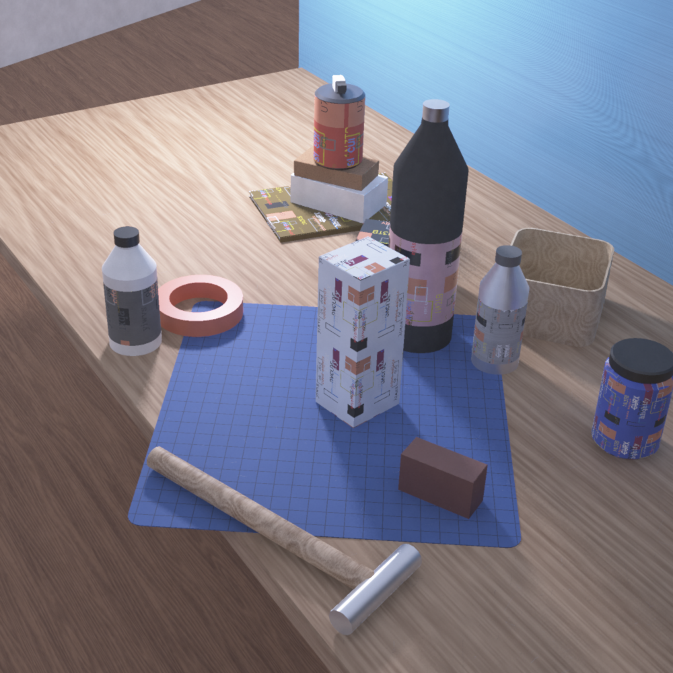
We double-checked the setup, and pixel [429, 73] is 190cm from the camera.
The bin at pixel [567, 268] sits 153cm from the camera.
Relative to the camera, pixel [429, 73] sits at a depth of 190cm.
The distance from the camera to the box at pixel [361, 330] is 119cm.
